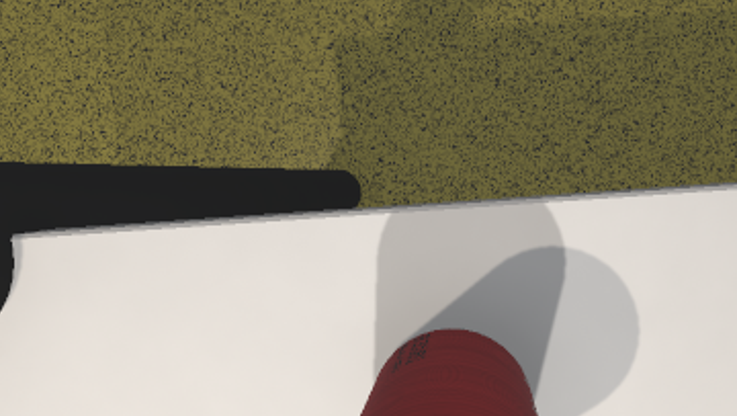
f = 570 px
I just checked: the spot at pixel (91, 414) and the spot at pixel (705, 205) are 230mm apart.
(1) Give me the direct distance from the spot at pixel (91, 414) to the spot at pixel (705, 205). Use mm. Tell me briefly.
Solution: The spot at pixel (91, 414) and the spot at pixel (705, 205) are 230mm apart.
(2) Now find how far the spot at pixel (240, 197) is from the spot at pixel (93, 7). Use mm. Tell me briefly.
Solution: The 3D distance between the spot at pixel (93, 7) and the spot at pixel (240, 197) comes to 653mm.
